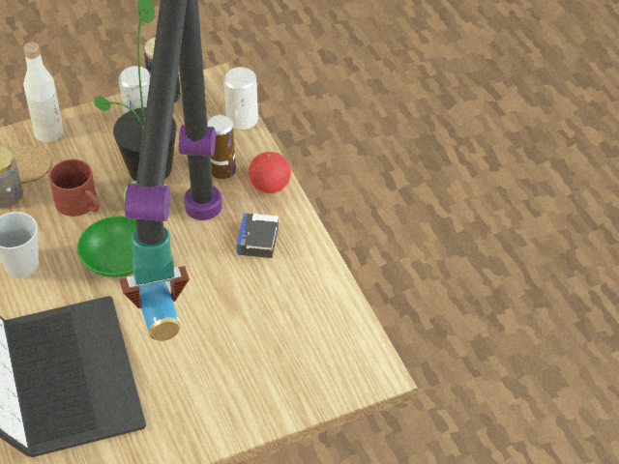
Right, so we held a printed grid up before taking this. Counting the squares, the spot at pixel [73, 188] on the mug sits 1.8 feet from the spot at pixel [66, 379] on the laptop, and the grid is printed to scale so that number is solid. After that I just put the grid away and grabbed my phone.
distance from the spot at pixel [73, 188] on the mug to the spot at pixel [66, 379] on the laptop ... 1.8 feet
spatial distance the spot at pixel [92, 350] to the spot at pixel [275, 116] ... 7 feet
